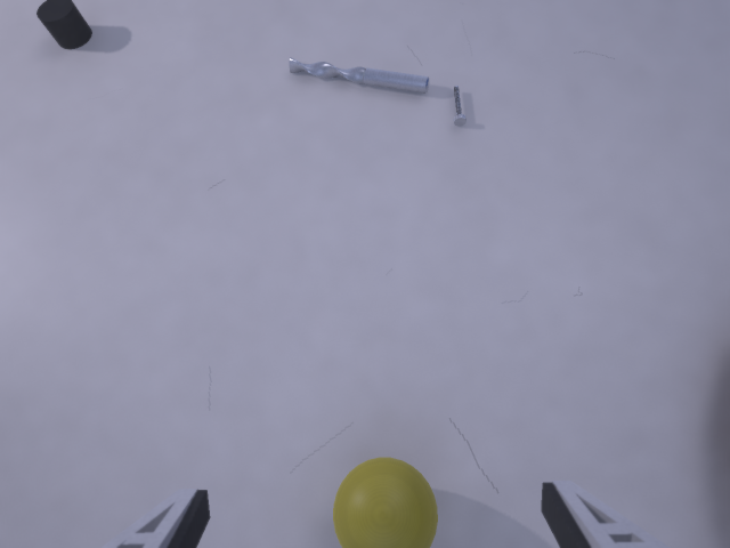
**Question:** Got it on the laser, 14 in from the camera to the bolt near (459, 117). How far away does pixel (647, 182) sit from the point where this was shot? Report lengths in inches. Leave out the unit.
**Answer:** 13.1

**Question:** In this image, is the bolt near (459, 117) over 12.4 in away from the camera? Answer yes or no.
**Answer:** yes

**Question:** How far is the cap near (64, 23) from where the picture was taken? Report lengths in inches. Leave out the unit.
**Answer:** 16.2

